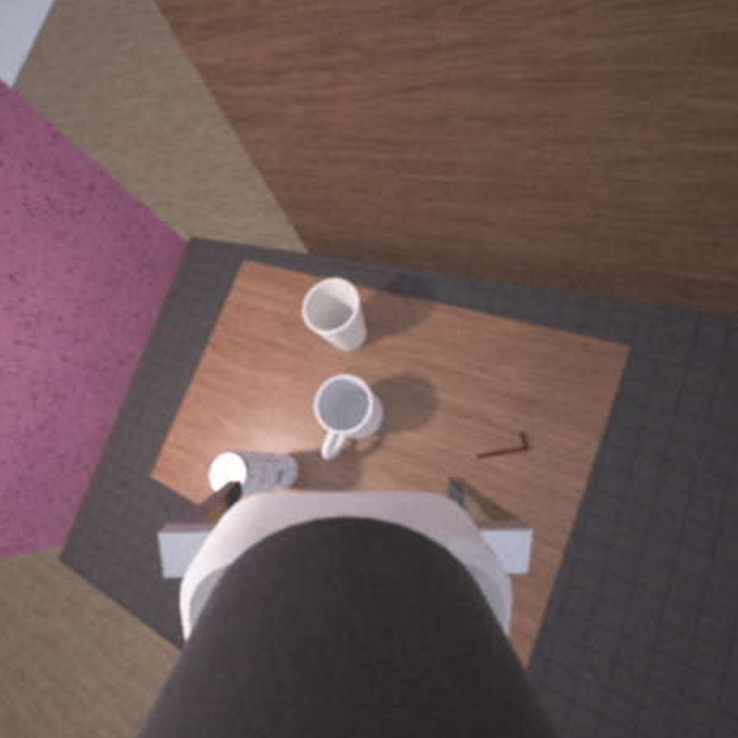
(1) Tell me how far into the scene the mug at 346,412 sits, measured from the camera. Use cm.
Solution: Roughly 45.4 cm from the viewpoint.
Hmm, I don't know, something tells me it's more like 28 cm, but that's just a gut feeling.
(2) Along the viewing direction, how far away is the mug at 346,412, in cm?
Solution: 45.4 cm from the camera.
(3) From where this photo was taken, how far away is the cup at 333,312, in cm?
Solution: 47.1 cm.
